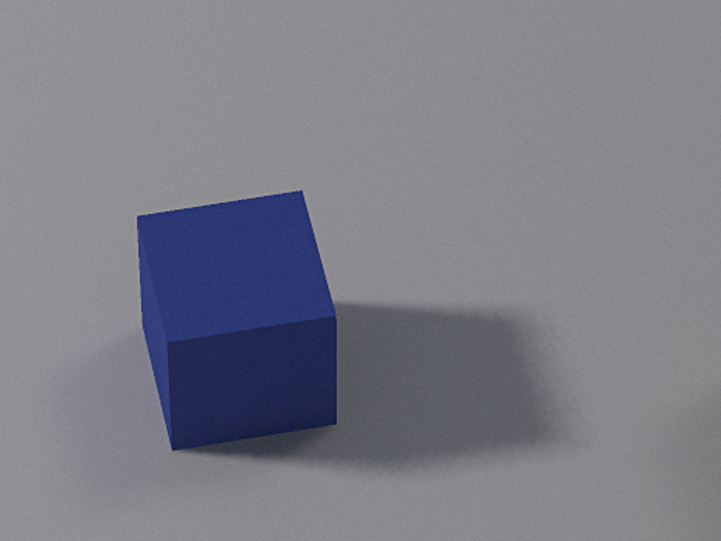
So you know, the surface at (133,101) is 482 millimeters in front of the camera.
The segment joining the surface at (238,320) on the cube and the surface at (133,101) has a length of 48 millimeters.
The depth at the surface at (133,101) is 482 millimeters.
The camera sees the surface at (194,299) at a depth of 443 millimeters.
